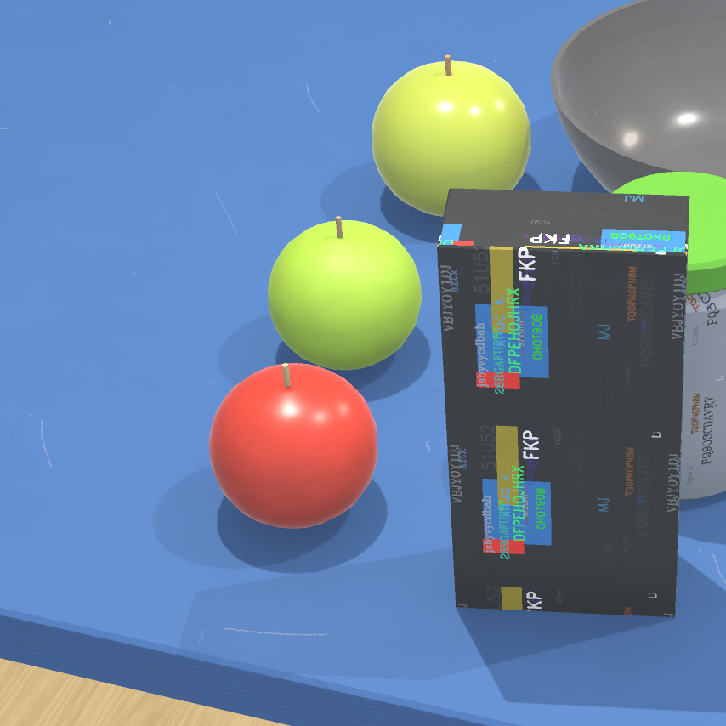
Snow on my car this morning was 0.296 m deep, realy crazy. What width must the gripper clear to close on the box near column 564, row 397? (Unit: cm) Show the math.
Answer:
Distance ≈ 79.9 cm
Endpoints: (445, 398), (682, 406)
Span in pixels = √((682 − 445)² + (406 − 398)²) = 237 px
Focal length ≈ 2170 px
Actual span = distance × span in pixels ÷ focal length = 79.9 × 237 ÷ 2170 = 8.7 cm
